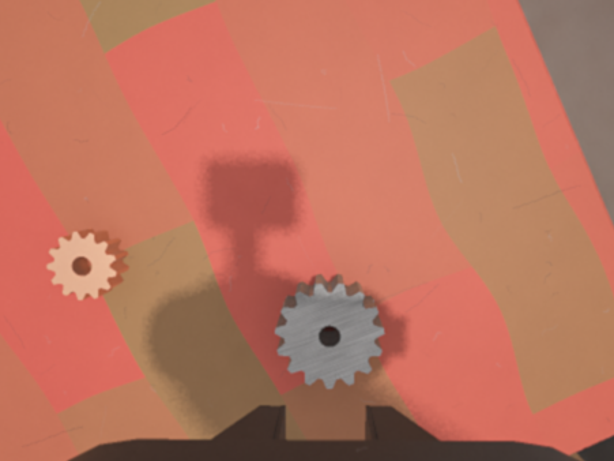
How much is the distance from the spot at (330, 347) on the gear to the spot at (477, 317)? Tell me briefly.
Around 7.9 centimeters, point to point.

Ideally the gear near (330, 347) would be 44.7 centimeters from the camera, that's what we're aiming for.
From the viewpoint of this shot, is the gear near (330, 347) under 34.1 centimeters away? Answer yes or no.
Yes.

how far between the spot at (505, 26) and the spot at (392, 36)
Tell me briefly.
Close to 5.4 centimeters.

